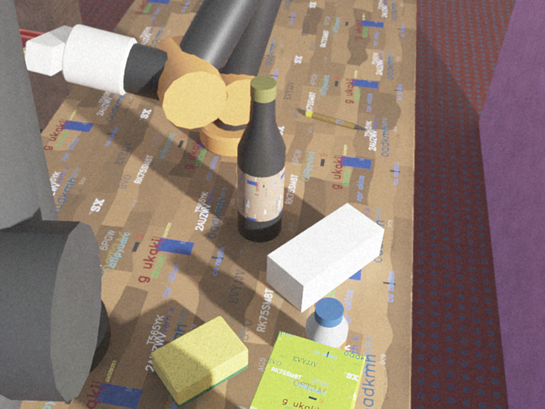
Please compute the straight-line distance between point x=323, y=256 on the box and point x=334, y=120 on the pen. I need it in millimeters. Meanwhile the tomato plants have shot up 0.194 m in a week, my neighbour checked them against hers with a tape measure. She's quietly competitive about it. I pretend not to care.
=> 341 mm.
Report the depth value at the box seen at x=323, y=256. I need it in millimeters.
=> 795 mm.
